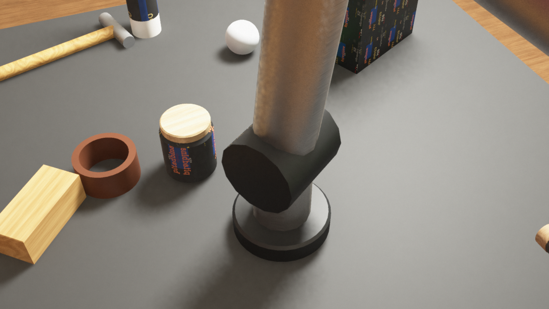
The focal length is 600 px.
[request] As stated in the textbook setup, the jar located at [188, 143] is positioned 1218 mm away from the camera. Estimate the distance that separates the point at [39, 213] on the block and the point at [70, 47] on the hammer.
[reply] 615 mm
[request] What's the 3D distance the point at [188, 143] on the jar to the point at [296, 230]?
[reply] 282 mm
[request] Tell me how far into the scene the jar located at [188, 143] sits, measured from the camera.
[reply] 1218 mm
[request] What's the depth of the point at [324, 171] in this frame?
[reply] 1325 mm
